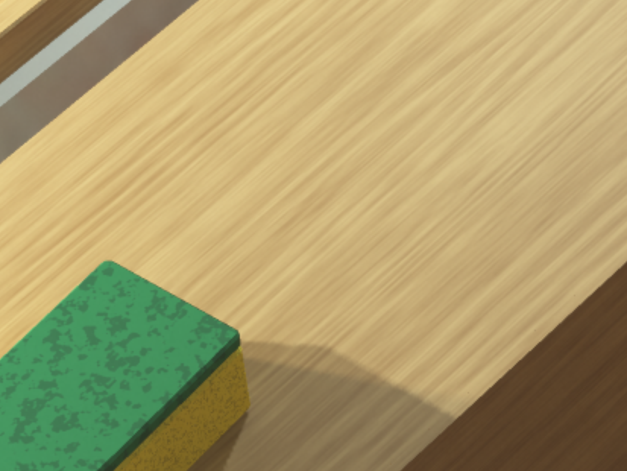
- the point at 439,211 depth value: 1.33 m
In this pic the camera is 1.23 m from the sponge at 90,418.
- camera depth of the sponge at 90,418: 1.23 m
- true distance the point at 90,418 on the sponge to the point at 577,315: 0.17 m
